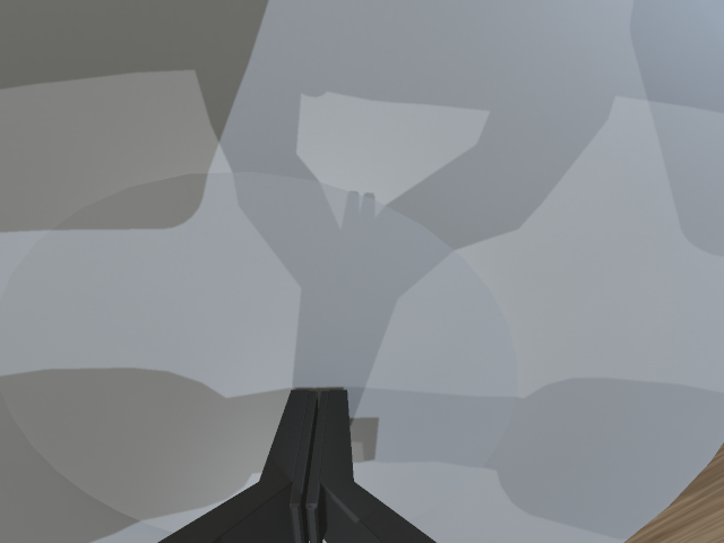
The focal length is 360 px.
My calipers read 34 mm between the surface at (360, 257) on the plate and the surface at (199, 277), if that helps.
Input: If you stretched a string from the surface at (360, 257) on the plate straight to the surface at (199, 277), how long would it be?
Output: 34 mm
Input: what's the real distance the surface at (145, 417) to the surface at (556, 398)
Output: 107 mm
